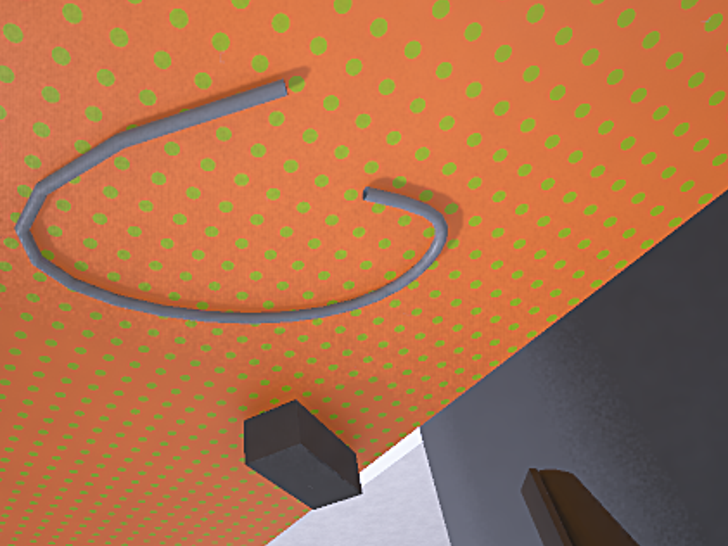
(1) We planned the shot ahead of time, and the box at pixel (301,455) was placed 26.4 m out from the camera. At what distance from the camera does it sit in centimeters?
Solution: About 26.4 cm, going by the photo. Is 26.4 m a typo?
